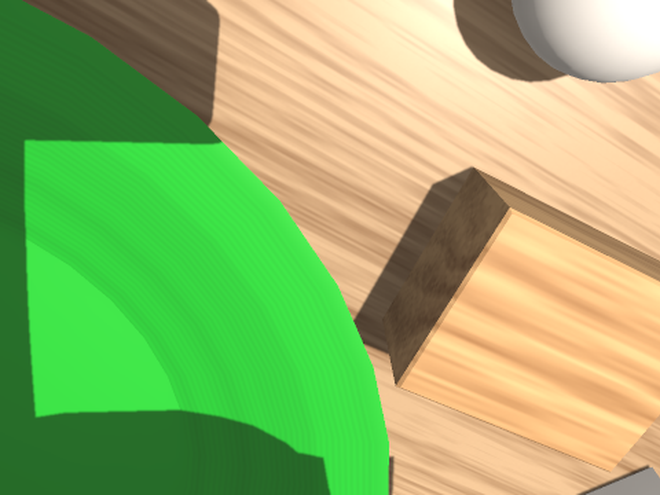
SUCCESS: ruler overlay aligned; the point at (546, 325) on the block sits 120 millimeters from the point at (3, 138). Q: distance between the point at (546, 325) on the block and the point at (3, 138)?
120 millimeters

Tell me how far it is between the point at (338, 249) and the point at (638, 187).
76 millimeters

